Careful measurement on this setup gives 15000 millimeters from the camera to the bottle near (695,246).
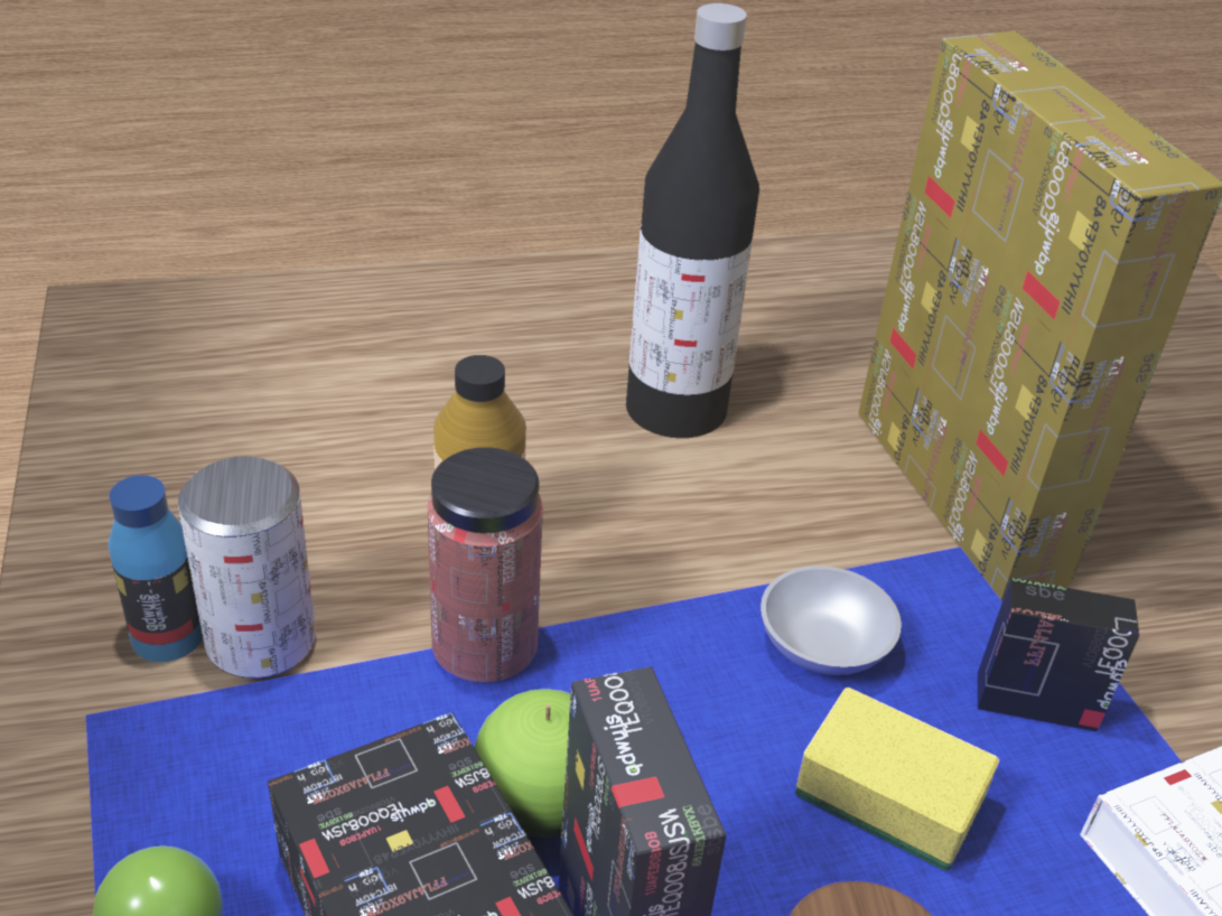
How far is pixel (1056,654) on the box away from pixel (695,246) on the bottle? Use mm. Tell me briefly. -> ~338 millimeters
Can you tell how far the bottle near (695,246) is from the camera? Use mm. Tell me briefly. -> I think there's been a mix-up: it looks like 904 millimeters, not 15000 millimeters.
